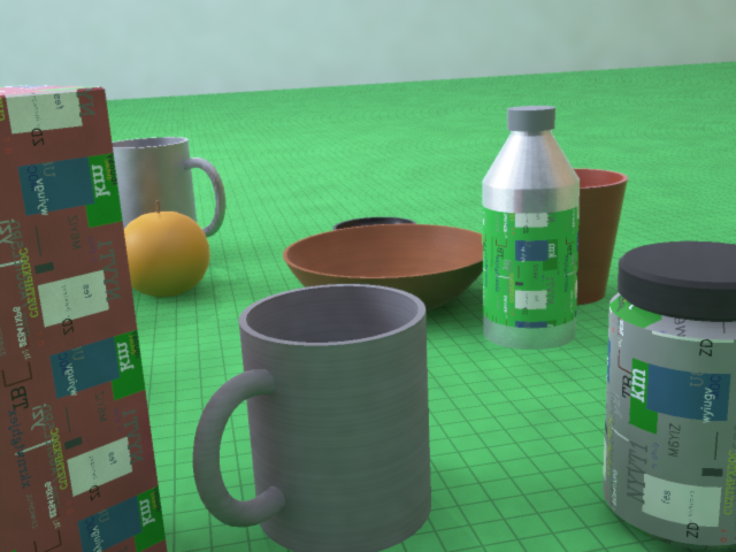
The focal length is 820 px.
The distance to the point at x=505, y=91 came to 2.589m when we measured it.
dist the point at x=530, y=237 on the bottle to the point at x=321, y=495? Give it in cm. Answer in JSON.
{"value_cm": 23.7}
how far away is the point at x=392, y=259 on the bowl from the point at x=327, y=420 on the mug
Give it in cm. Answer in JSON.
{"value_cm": 37}
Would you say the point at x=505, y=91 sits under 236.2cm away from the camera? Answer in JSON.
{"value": false}
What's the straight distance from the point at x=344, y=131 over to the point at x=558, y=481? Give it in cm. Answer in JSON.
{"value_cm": 141.7}
